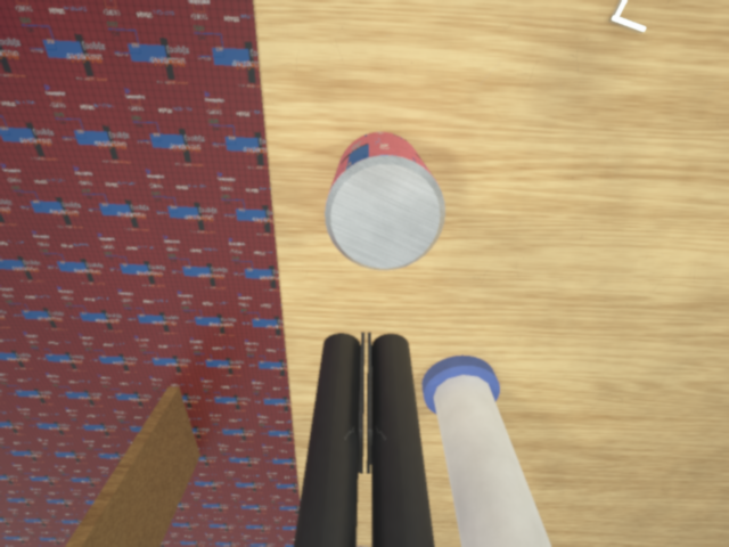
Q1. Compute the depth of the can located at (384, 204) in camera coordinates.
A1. 20.6cm

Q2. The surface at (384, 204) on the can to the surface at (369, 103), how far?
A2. 12cm

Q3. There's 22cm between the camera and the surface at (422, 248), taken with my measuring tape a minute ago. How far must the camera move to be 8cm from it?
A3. 14cm

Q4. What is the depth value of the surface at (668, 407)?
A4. 44.8cm

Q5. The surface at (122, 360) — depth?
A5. 160.2cm

